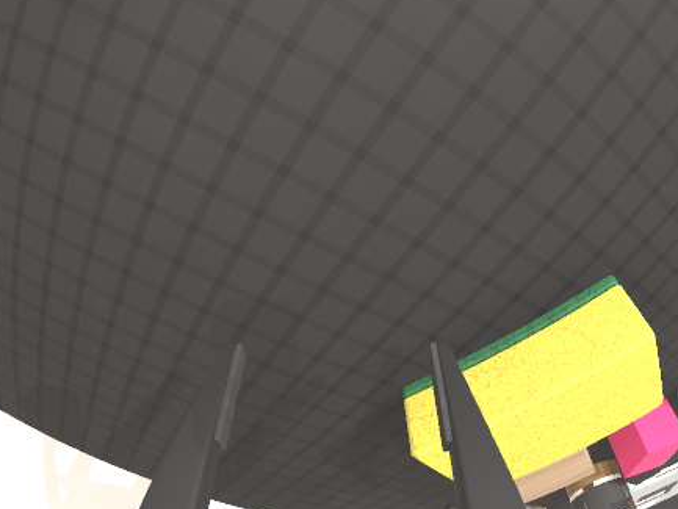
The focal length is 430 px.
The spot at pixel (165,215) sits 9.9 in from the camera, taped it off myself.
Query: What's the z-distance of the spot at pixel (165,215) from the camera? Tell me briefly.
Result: Depth: 9.9 in.
